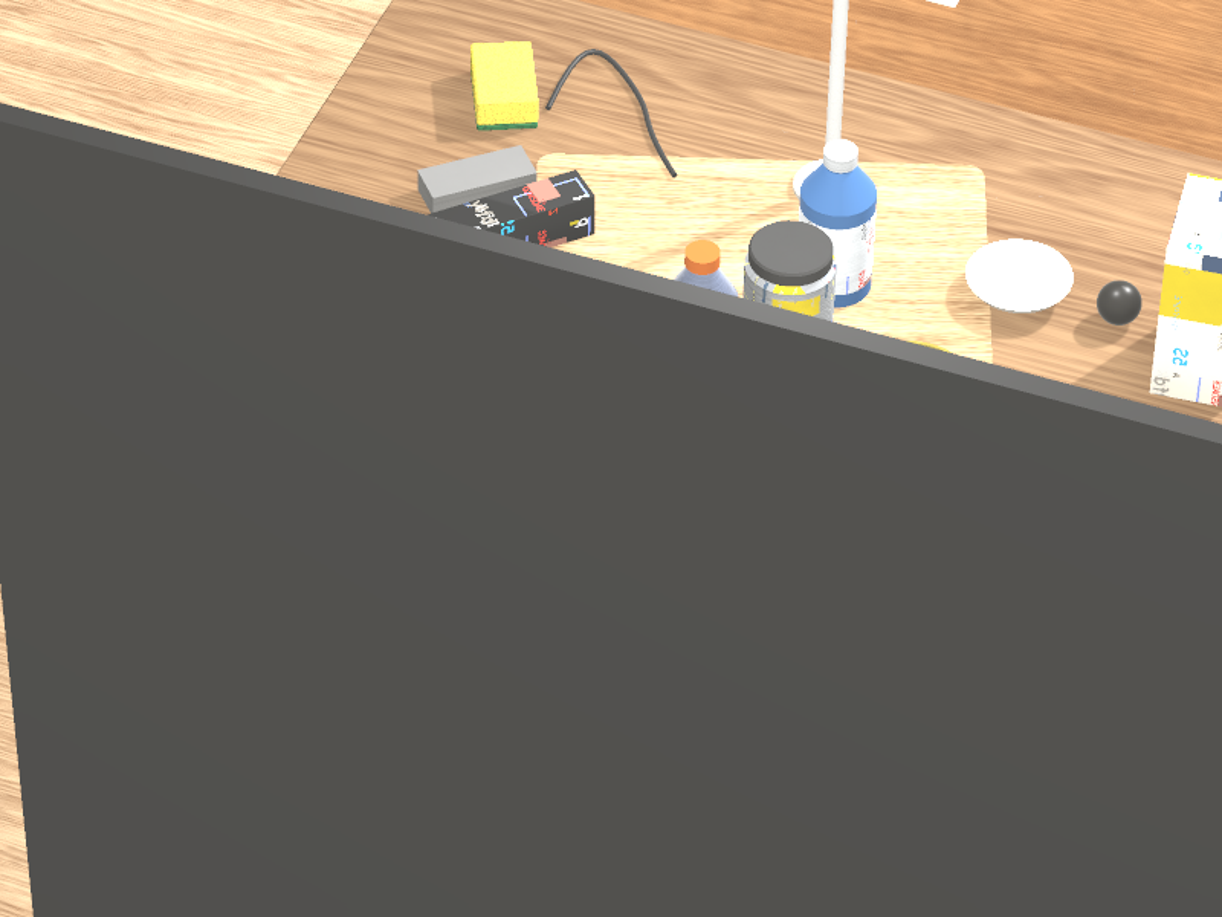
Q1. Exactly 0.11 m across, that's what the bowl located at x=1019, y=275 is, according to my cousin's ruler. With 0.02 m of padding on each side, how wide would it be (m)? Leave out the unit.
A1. 0.15

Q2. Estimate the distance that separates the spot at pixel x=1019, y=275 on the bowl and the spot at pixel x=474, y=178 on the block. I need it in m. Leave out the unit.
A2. 0.58

